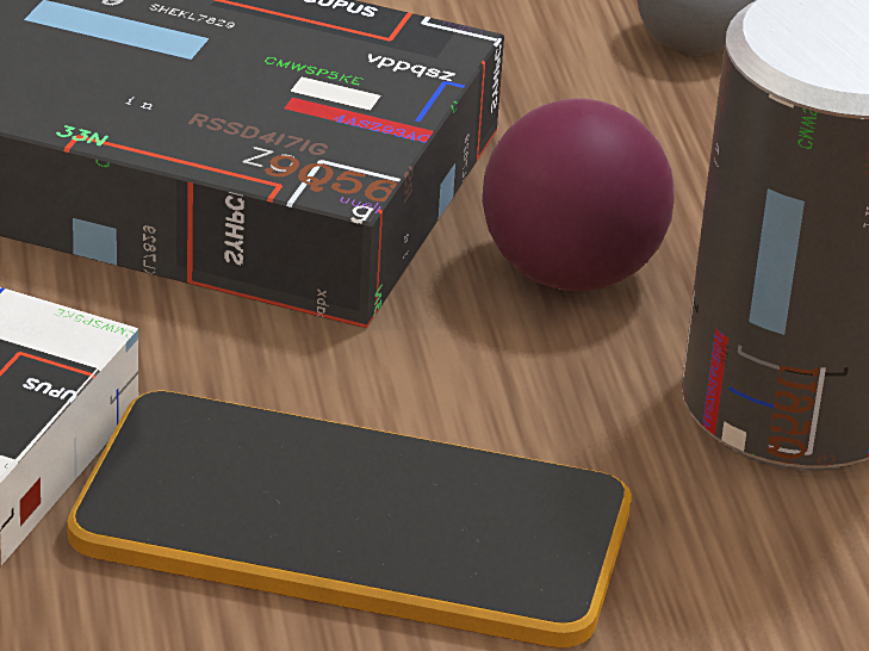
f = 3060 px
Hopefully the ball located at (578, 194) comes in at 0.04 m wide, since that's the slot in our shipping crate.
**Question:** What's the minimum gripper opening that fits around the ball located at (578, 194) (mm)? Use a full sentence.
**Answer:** The ball located at (578, 194) measures 55 millimetres across.

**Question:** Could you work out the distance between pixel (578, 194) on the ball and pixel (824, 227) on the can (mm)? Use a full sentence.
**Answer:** Taking depth into account, pixel (578, 194) on the ball and pixel (824, 227) on the can are 100 millimetres apart.

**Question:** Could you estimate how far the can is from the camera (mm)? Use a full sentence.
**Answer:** The z-distance from the camera to the can is 799 millimetres.

